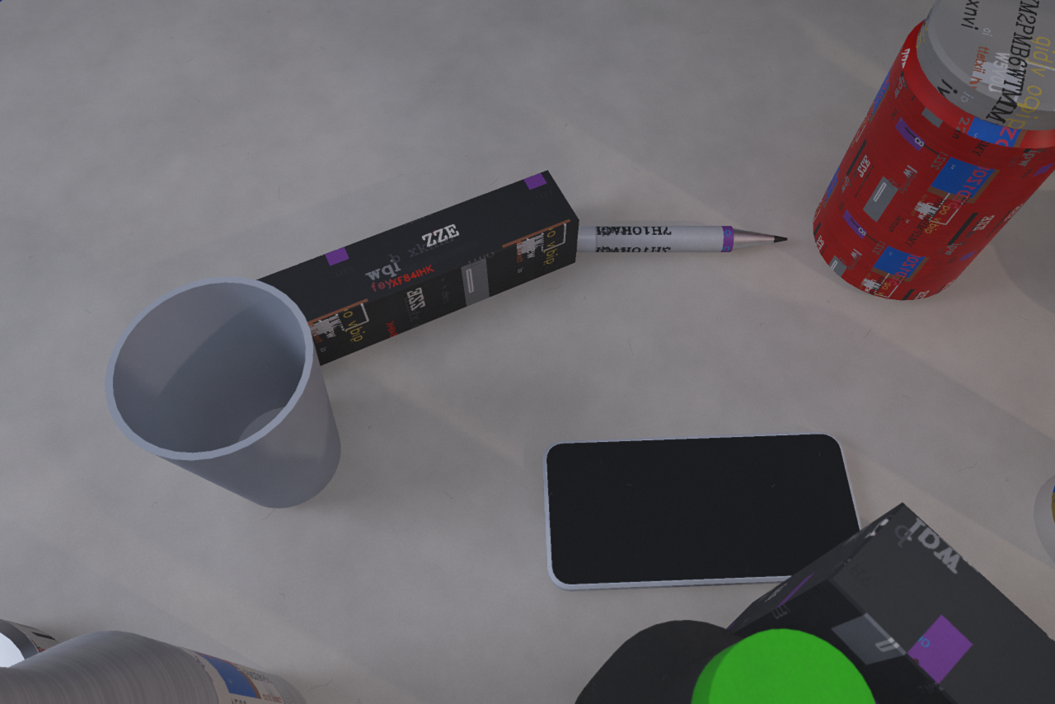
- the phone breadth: 2.9 in
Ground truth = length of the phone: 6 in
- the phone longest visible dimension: 6 in
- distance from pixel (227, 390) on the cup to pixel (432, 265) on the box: 4.7 in
